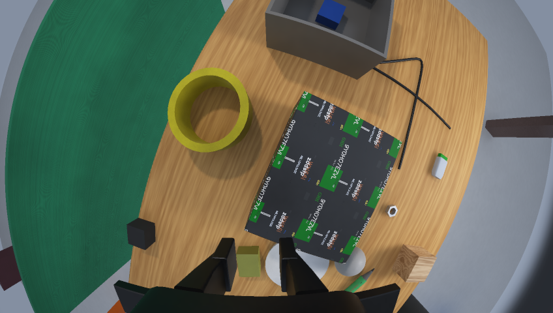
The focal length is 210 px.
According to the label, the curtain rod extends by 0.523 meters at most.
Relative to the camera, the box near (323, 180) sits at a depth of 0.177 meters.
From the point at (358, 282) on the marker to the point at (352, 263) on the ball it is 0.075 meters.
